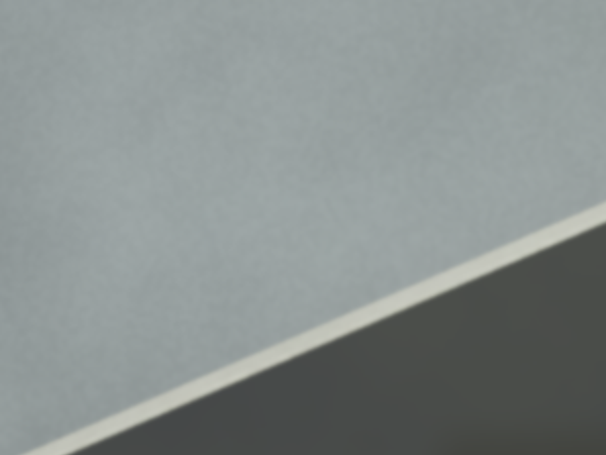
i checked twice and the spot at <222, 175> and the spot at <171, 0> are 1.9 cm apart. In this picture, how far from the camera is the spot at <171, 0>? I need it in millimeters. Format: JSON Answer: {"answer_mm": 126}
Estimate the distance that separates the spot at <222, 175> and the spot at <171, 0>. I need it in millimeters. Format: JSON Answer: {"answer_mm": 19}
